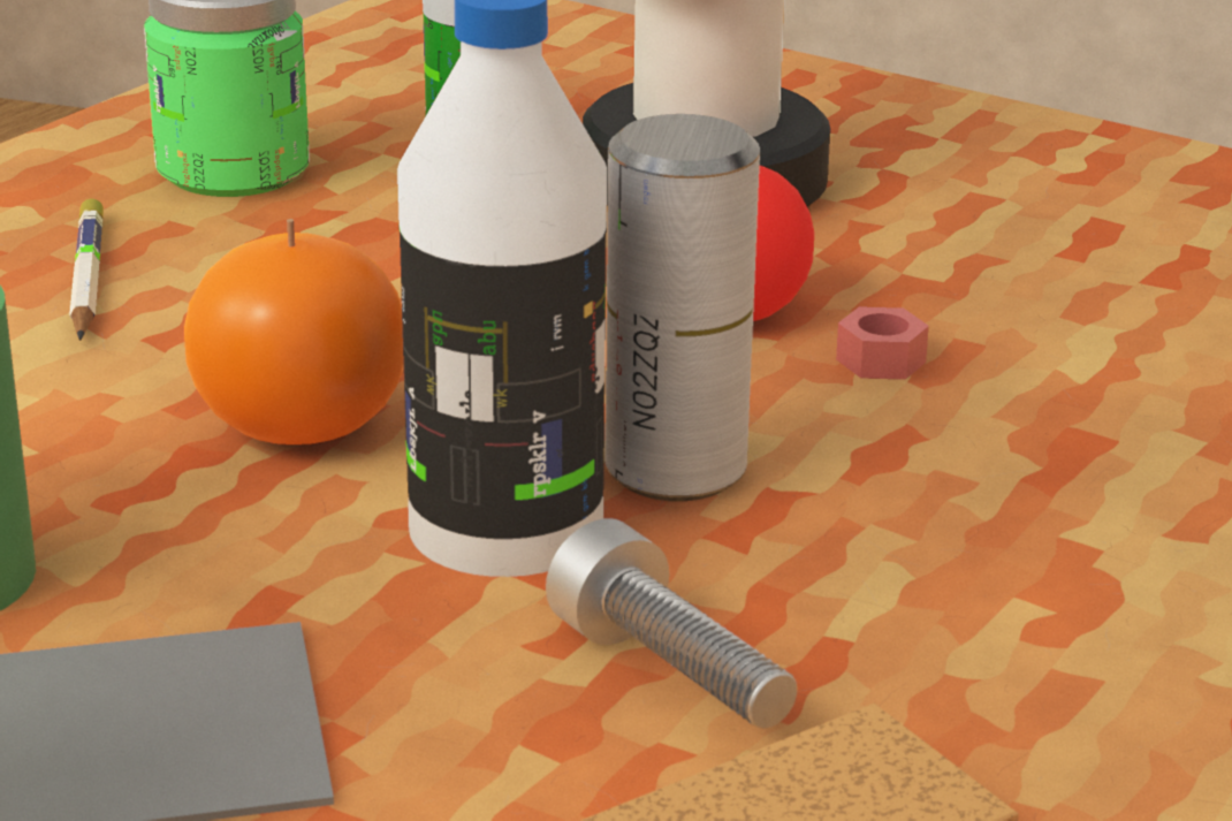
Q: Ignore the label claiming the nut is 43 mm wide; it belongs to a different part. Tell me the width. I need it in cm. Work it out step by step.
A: Depth ≈ 99.2 cm
Edge pixels: (837, 341), (926, 344)
Size in the image = √((926 - 837)² + (344 - 341)²) = 89 px
Focal length ≈ 2440 px
Physical size = depth · size in the image / focal length = 99.2 · 89 / 2440 = 3.6 cm
